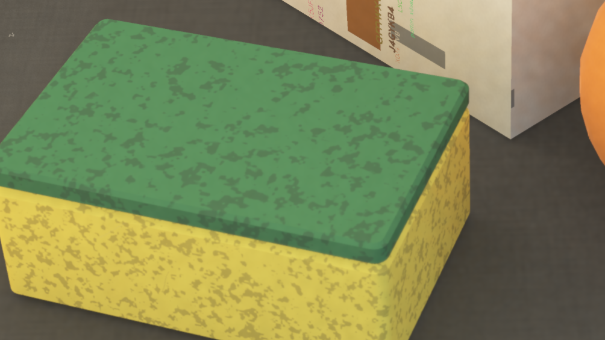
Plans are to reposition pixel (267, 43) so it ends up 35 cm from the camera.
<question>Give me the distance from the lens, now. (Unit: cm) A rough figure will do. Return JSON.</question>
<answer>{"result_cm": 53}</answer>
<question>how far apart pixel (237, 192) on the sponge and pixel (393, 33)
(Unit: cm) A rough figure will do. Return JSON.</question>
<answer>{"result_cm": 11}</answer>
